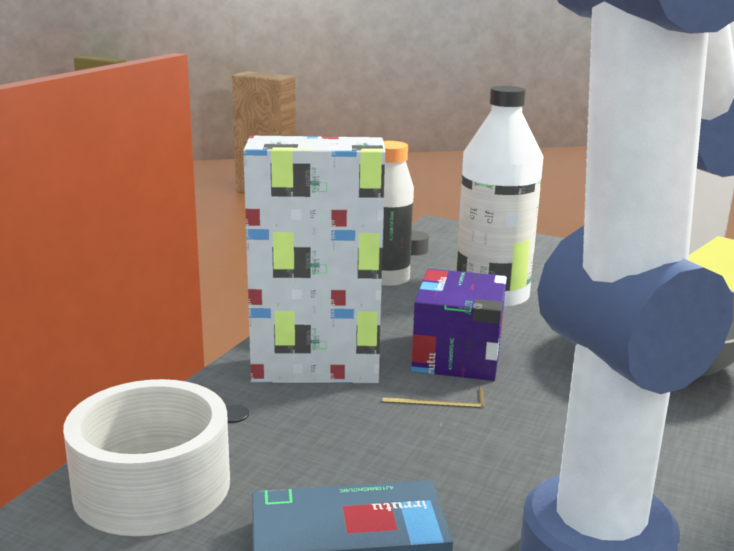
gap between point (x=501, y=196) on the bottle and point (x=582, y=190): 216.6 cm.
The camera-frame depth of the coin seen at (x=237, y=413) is 48.4 cm.
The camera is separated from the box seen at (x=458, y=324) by 51.8 cm.
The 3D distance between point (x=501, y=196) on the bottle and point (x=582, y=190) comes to 216.6 cm.
